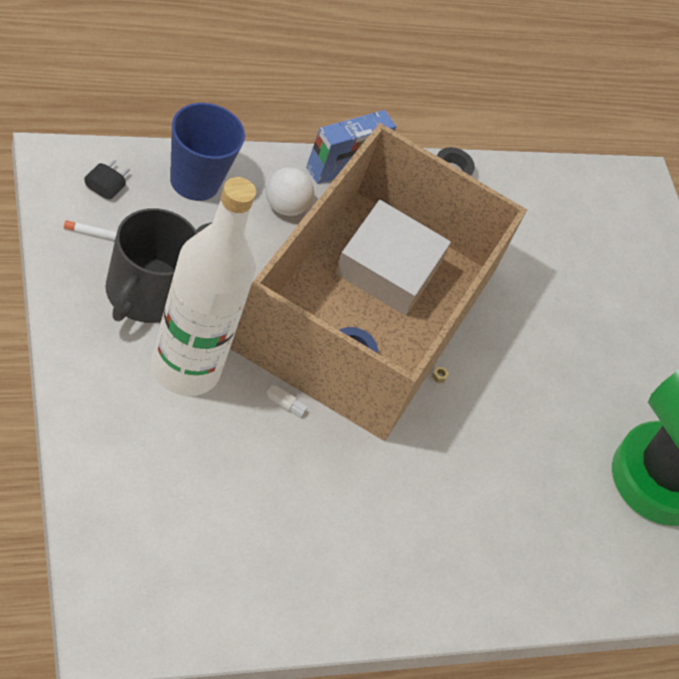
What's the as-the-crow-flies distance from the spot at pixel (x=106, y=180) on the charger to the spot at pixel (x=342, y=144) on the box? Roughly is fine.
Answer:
28cm
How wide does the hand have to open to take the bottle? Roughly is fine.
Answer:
7cm
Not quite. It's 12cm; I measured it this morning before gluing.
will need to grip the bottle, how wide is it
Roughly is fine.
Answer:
12cm
